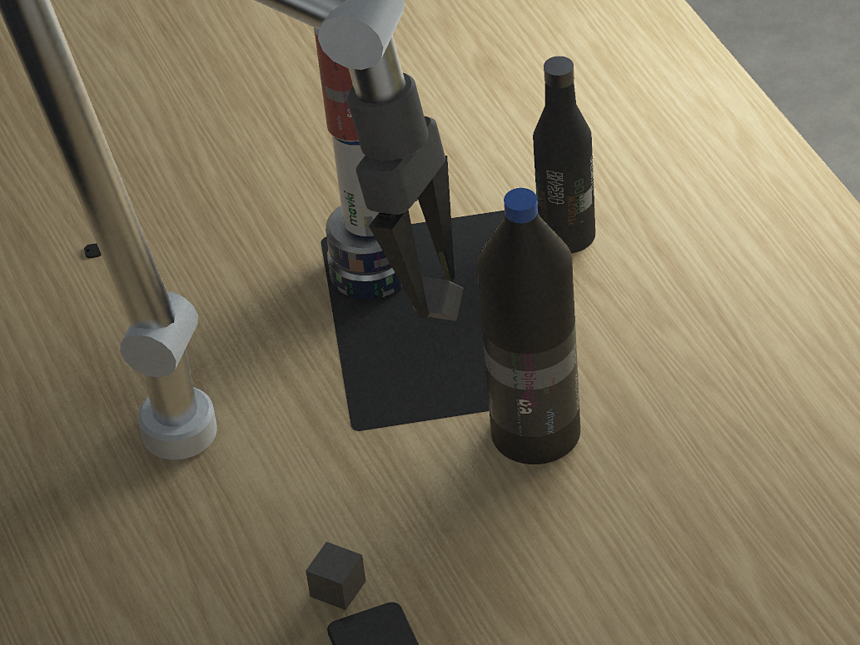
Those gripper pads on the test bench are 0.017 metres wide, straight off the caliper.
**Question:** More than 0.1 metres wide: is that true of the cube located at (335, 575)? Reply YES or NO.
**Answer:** NO

